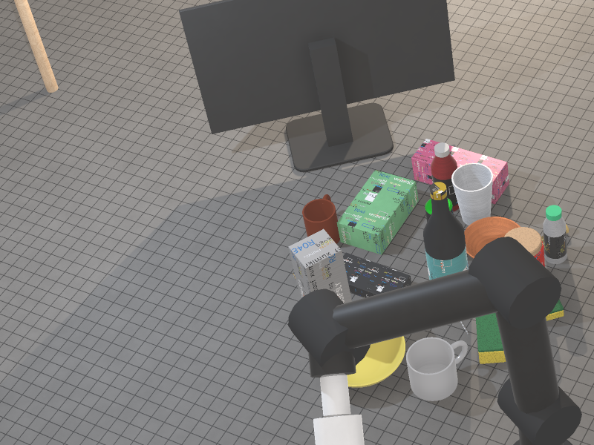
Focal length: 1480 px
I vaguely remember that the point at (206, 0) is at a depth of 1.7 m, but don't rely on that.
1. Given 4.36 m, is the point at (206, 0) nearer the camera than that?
Yes.
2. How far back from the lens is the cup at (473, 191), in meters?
2.9 m.
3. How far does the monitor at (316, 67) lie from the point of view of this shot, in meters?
3.05 m.
